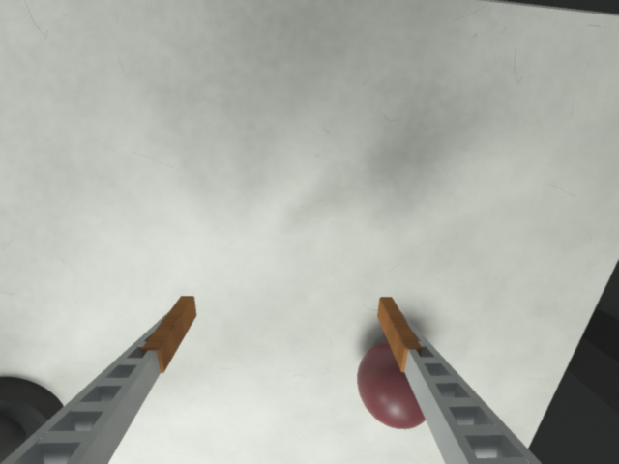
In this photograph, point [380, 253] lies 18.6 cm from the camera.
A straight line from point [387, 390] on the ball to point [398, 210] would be 11.2 cm long.
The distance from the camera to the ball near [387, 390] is 16.6 cm.
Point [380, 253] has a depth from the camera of 18.6 cm.
